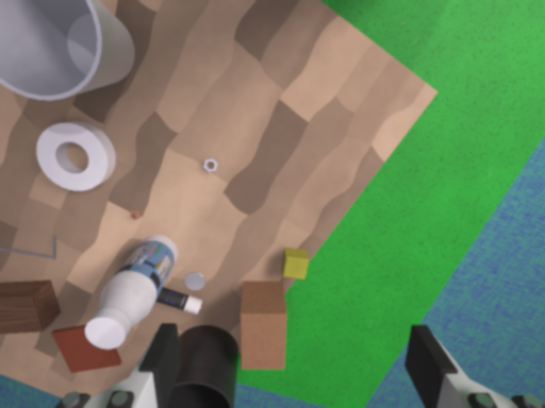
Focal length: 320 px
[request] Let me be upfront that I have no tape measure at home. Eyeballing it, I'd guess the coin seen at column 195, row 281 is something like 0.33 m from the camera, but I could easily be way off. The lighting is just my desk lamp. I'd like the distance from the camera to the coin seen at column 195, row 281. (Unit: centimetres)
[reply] Estimated at 38.5 cm.
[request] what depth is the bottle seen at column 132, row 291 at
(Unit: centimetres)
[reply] Close to 27.2 cm.
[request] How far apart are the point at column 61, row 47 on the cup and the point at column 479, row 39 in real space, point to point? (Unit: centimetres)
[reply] It comes to 39.2 cm.
